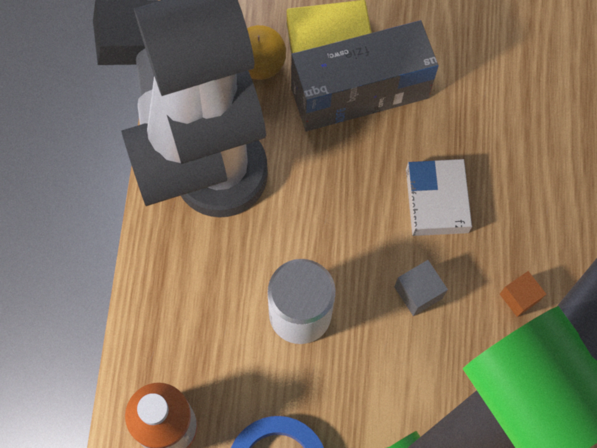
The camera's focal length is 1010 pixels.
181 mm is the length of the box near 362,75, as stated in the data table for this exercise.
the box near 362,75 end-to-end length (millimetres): 181
